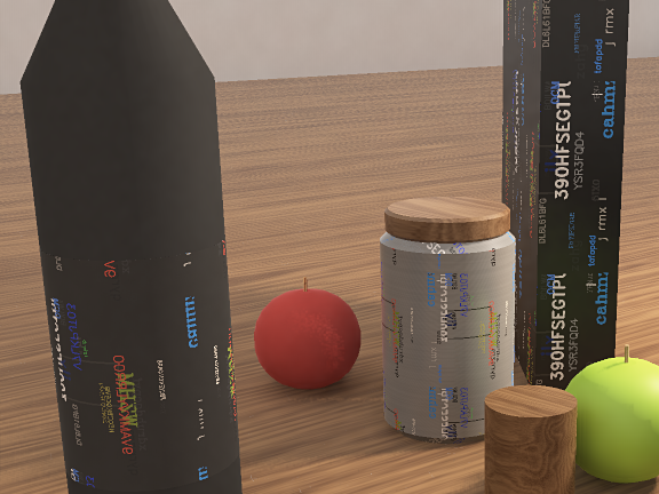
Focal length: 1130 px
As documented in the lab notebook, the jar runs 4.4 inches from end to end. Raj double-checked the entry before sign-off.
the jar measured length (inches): 4.4
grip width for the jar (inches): 2.3
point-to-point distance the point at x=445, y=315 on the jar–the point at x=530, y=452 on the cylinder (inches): 3.4
